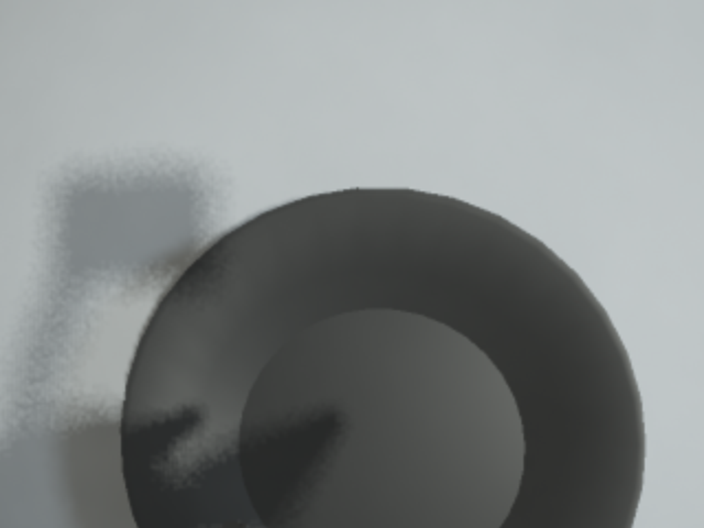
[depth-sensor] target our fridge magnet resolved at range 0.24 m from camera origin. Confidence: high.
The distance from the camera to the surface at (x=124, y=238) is 0.227 m.
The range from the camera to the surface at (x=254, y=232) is 0.201 m.
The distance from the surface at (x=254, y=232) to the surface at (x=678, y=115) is 0.153 m.
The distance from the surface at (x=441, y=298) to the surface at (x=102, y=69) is 0.155 m.
